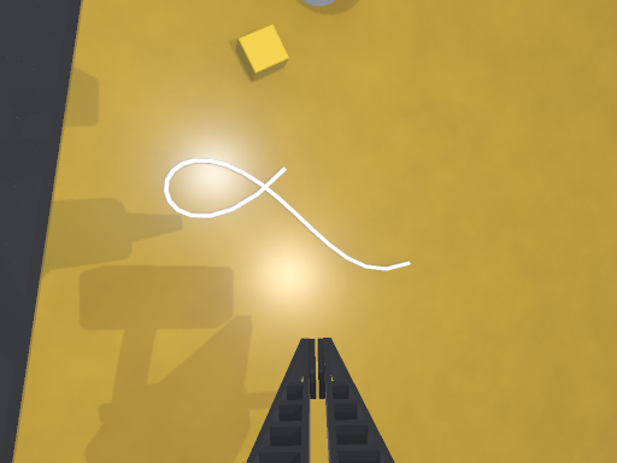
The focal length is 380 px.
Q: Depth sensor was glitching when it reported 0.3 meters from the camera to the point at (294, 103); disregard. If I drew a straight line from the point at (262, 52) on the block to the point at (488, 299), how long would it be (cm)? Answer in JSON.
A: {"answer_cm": 30.3}
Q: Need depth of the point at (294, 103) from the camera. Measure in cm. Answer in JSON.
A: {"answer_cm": 31.4}
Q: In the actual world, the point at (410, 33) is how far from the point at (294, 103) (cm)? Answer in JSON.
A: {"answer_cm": 12.5}
